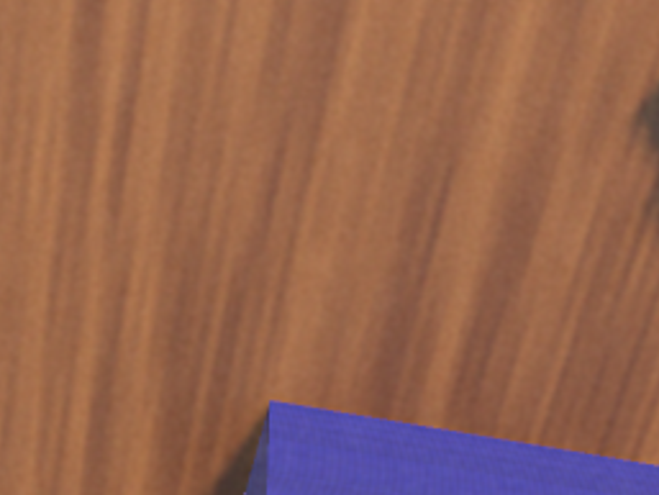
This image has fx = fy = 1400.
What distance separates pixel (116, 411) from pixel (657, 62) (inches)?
4.2in
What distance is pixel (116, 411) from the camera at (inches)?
9.5in
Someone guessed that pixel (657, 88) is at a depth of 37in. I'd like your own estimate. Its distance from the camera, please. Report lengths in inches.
8.3in
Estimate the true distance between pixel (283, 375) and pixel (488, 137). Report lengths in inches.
2.2in
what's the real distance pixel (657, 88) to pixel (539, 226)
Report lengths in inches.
1.2in
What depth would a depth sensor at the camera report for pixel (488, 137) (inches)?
8.4in
